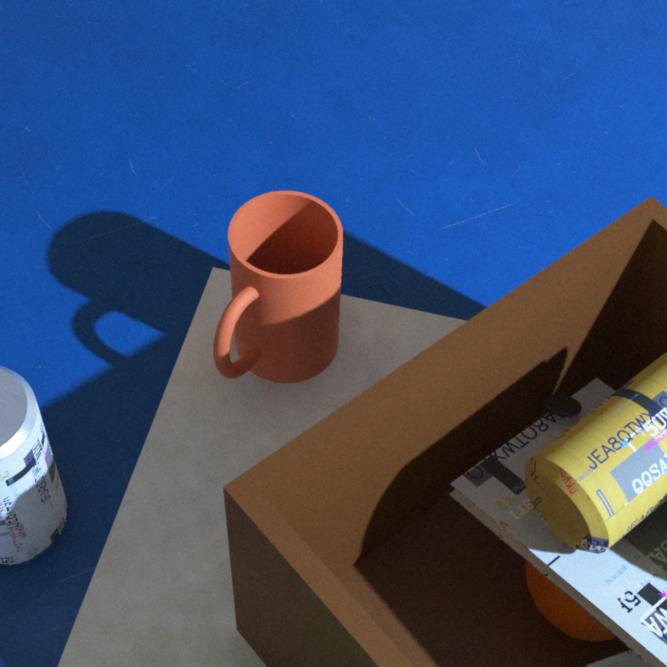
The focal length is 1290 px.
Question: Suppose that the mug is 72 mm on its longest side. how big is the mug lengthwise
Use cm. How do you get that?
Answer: Actual size ≈ 7.2 cm (as stated)
No estimate is needed, so the answer is 7.2 cm.
